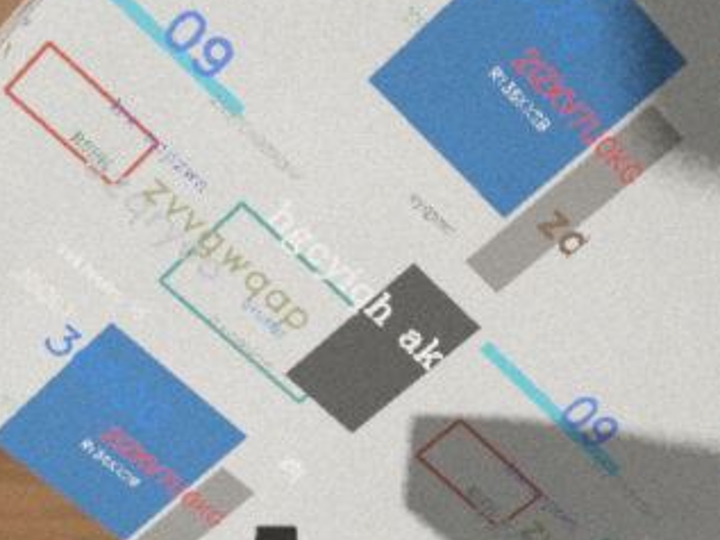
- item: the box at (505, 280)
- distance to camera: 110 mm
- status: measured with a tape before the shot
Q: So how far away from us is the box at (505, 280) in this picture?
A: 110 mm
